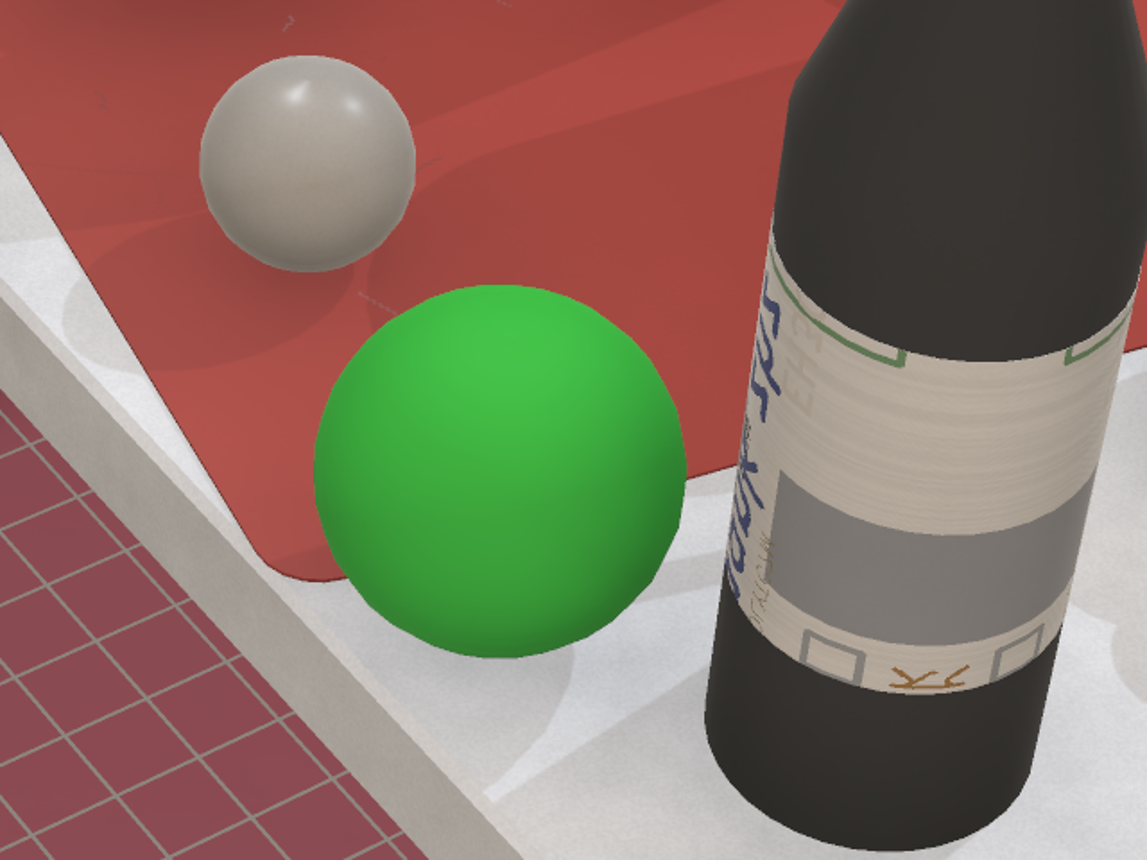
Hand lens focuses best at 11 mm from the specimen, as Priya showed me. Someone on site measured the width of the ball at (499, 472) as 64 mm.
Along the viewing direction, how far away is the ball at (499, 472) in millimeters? approx. 697 mm
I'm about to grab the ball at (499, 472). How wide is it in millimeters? 64 mm
